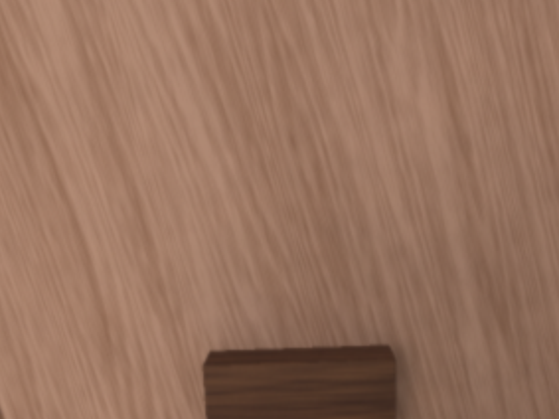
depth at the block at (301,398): 36.1cm
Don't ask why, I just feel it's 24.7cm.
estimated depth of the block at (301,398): 36.1cm
